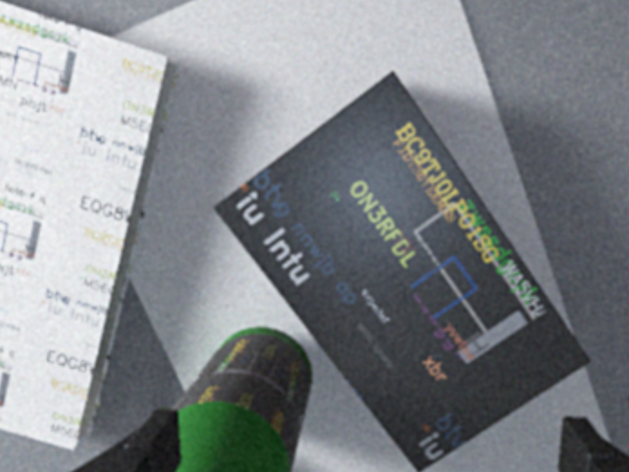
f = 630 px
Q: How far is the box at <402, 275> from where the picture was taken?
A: The depth of the box at <402, 275> is 30.8cm.
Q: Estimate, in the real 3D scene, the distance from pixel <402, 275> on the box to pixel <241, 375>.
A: The segment joining pixel <402, 275> on the box and pixel <241, 375> has a length of 9.1cm.
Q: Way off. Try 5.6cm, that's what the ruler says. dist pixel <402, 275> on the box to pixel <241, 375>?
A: A string stretched from pixel <402, 275> on the box to pixel <241, 375> would measure 5.6cm.
